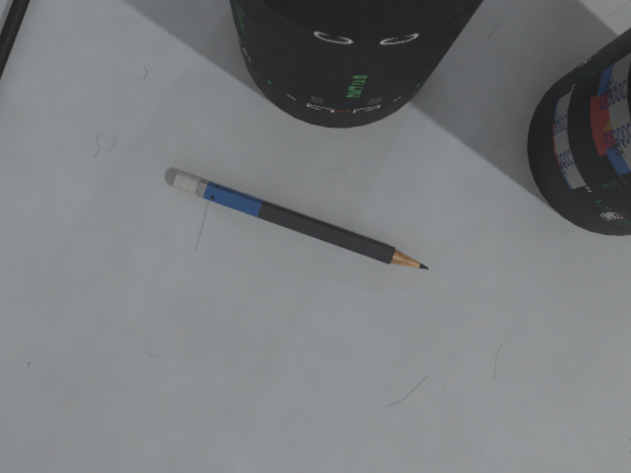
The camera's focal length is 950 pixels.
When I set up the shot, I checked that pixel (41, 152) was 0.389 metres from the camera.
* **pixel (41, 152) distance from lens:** 0.389 metres
